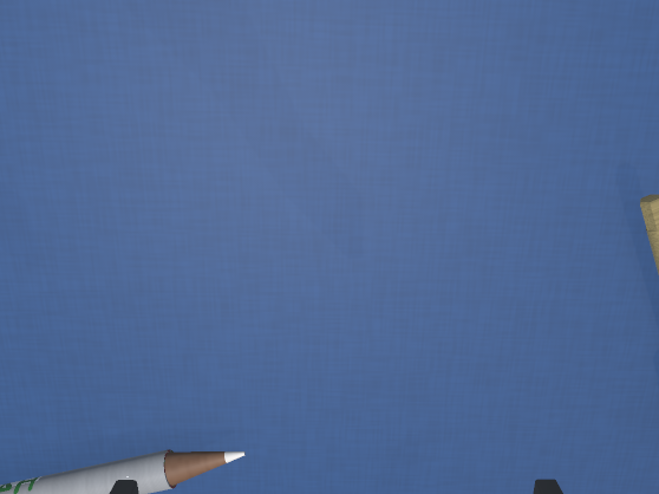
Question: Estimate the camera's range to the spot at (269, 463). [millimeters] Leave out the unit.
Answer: 227

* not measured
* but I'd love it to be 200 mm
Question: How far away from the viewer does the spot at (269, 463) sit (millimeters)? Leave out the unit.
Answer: 227

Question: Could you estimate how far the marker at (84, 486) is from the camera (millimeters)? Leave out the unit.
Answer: 214

